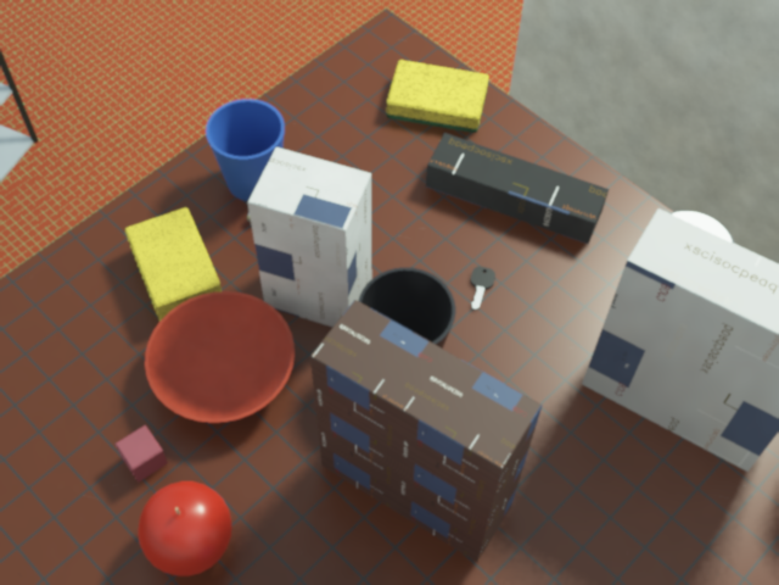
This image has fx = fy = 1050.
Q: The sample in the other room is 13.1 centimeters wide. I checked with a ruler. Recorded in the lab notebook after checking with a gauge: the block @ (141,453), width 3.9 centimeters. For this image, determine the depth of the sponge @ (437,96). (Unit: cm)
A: 145.9
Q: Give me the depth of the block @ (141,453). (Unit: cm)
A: 116.6
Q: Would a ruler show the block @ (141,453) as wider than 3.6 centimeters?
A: Yes.
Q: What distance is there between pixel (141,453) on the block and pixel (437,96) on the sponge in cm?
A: 63.6
